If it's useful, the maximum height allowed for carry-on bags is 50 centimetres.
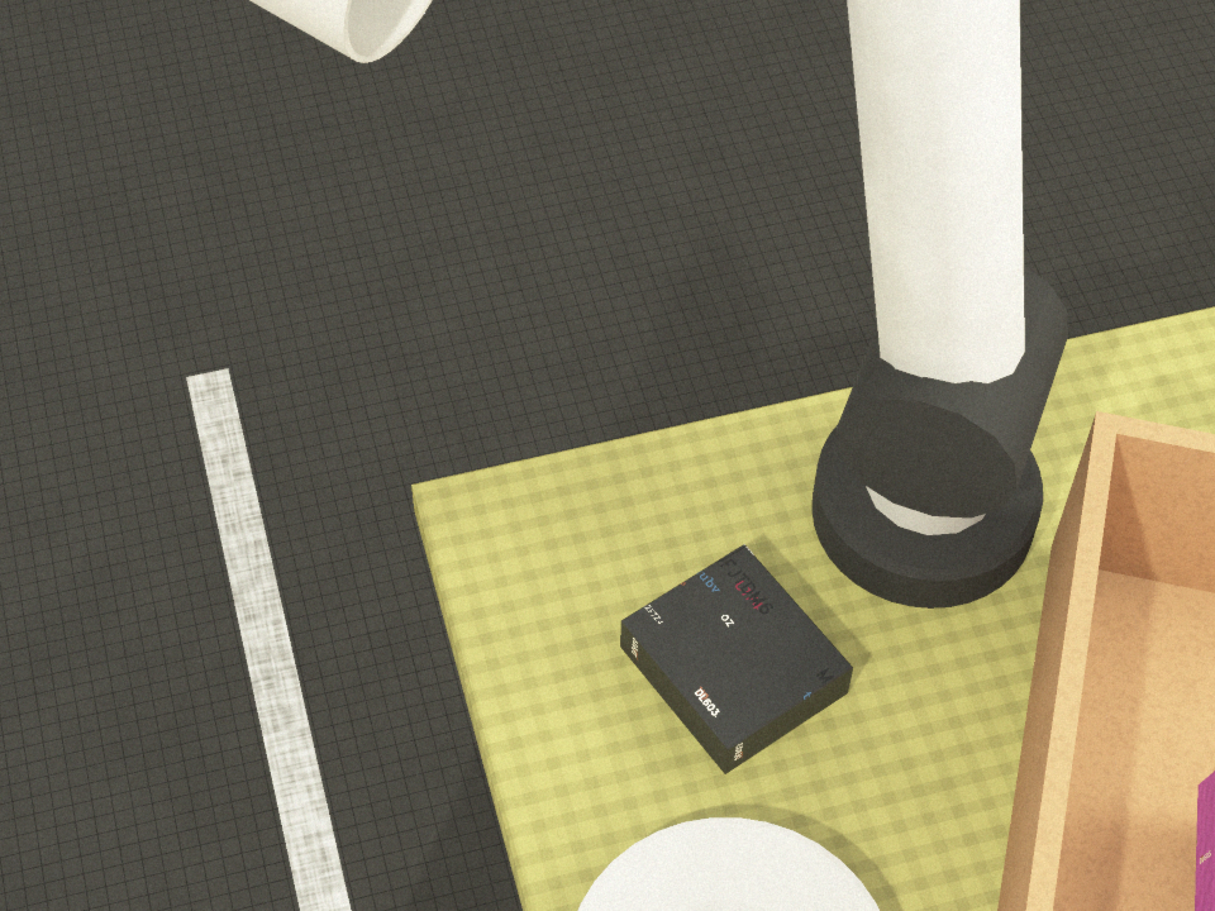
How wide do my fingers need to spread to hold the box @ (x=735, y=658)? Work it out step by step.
Distance ≈ 109.4 cm
Edges: (671, 708), (797, 605)
Size in the image = √((797 - 671)² + (708 - 605)²) = 163 px
Focal length ≈ 2250 px
Physical size = distance · size in the image / focal length = 109.4 · 163 / 2250 = 7.9 cm
